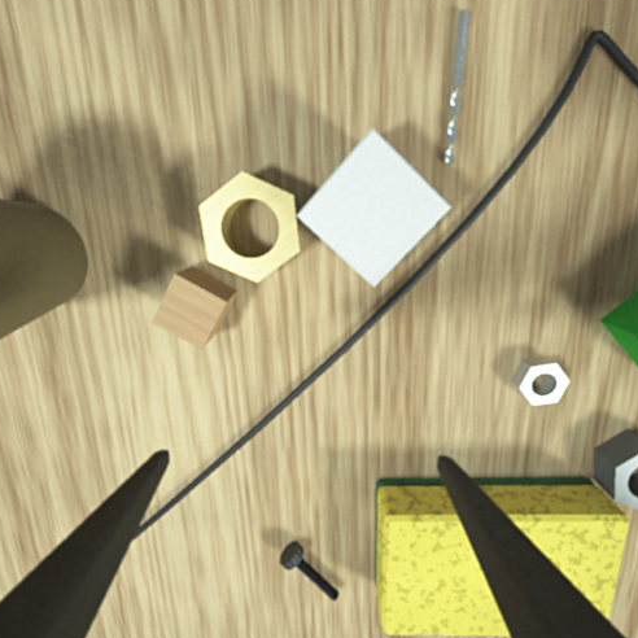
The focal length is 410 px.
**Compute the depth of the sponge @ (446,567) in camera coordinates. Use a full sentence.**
The range from the camera to the sponge @ (446,567) is 20 cm.

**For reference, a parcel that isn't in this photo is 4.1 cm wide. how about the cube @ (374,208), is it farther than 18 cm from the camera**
No.

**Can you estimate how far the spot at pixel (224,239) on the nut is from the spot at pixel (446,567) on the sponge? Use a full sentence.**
Measured point to point, the spot at pixel (446,567) on the sponge and the spot at pixel (224,239) on the nut are 18 cm apart.

